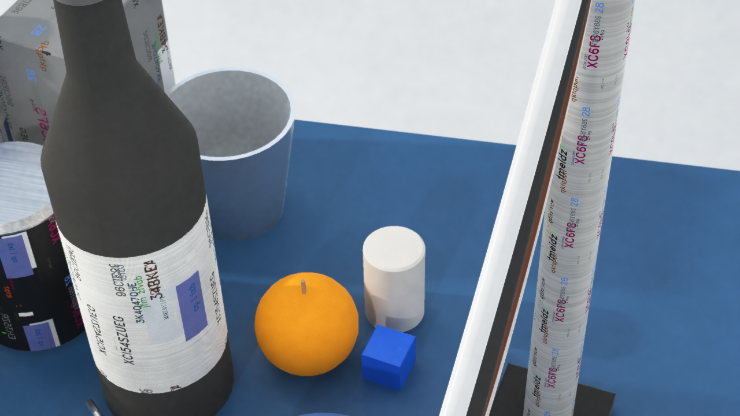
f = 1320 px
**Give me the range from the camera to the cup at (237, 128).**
868 millimetres.

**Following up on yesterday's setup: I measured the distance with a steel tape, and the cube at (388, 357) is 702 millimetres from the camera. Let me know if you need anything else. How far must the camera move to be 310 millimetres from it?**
392 millimetres.

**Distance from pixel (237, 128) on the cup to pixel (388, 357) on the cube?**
189 millimetres.

